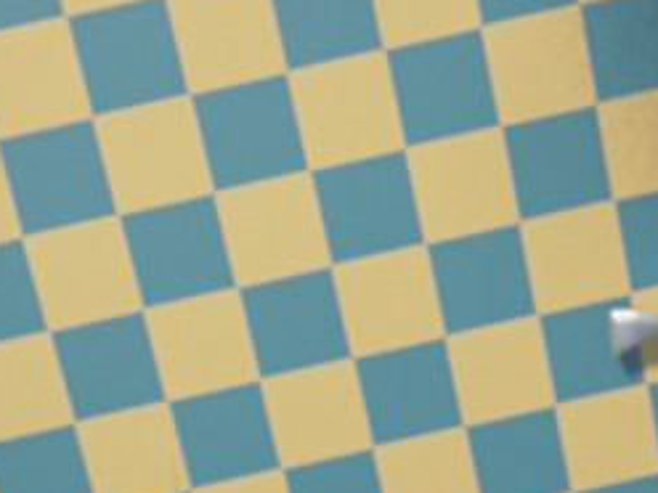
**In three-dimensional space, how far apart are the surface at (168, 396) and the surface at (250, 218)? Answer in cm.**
2.8 centimeters

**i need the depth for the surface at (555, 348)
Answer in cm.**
13.2 centimeters

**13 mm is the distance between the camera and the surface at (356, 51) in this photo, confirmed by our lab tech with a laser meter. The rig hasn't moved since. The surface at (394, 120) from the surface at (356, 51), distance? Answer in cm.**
1.1 centimeters

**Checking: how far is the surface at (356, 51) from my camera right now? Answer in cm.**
That 13 mm doesn't fit this picture. I'd estimate 12.8 centimeters.

